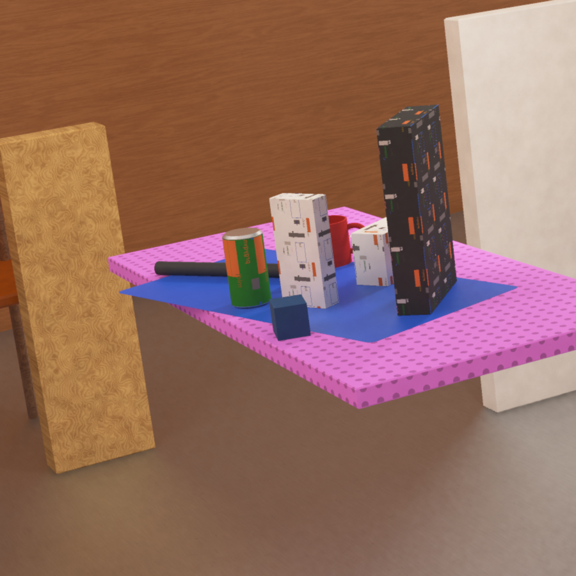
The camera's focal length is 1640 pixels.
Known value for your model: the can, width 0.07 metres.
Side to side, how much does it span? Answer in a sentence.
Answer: Edge to edge, the can spans 0.07 metres.
